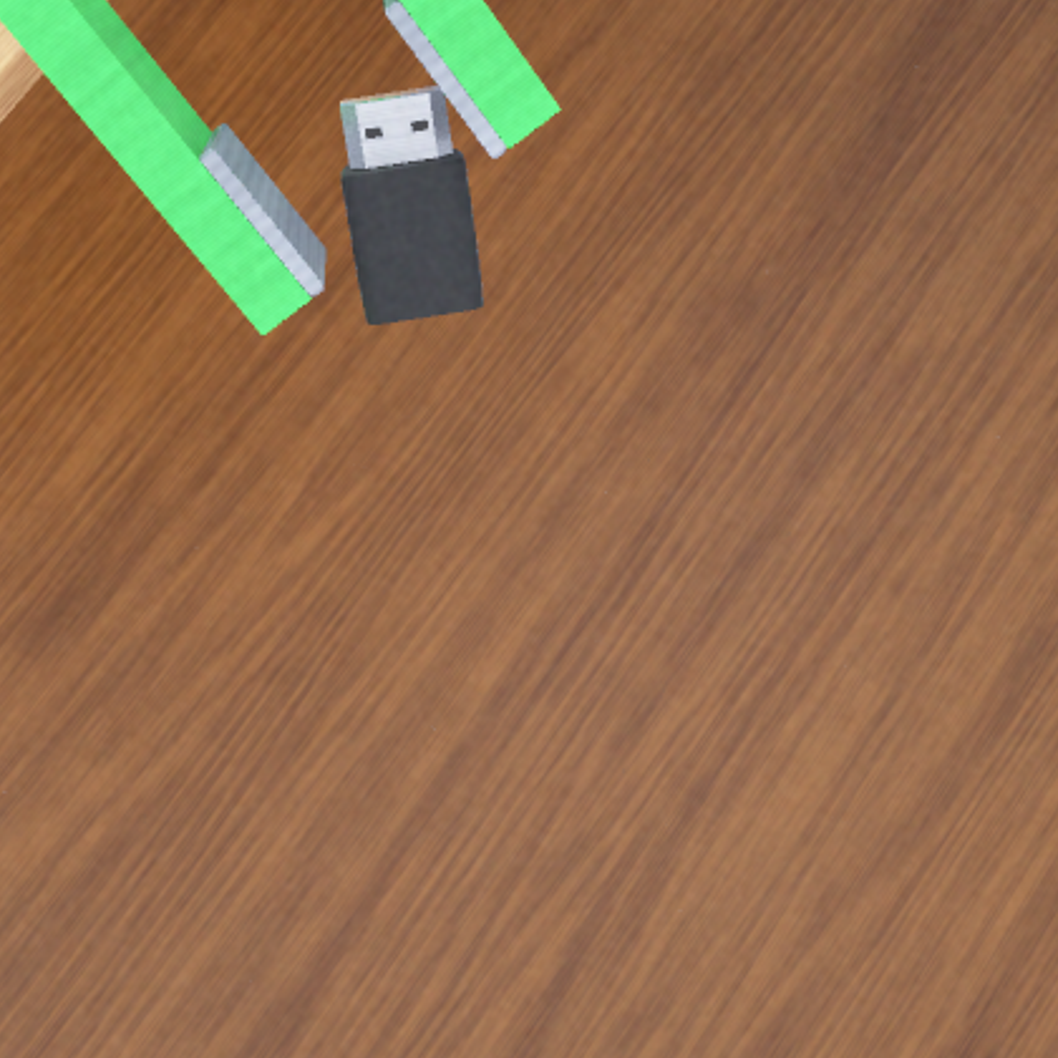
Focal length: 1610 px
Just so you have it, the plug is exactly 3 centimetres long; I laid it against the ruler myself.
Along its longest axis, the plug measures 3 centimetres.
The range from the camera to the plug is 21.7 centimetres.
